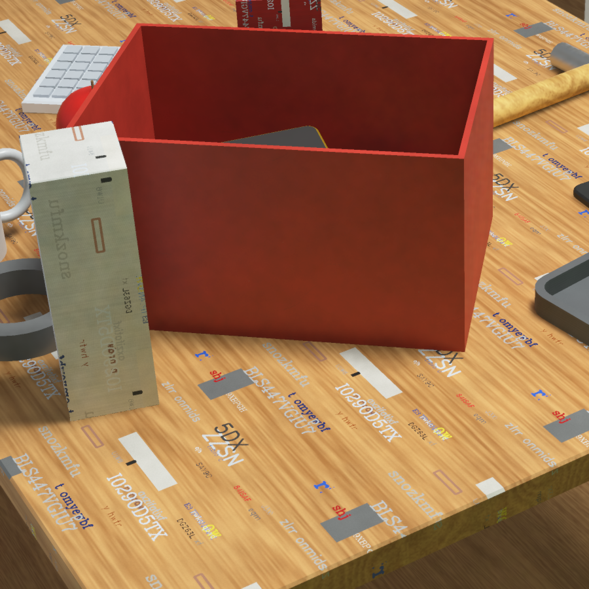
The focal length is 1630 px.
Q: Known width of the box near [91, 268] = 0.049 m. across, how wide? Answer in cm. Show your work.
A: Physical span = 4.9 cm (from the question)
There's nothing to calculate: the width is 4.9 cm.
